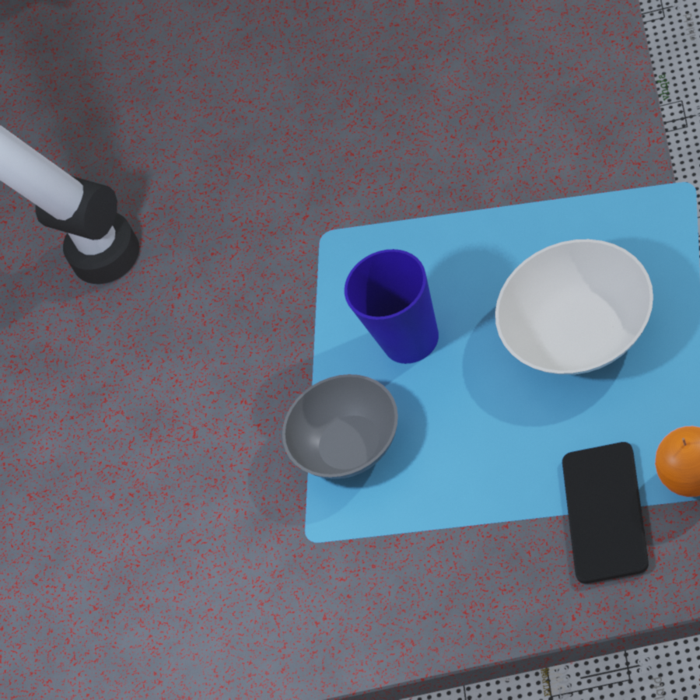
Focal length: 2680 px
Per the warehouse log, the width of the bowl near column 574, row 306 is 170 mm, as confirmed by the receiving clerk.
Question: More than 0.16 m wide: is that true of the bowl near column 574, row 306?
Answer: yep

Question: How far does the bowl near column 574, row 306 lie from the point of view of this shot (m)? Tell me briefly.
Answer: Depth: 2.9 m.

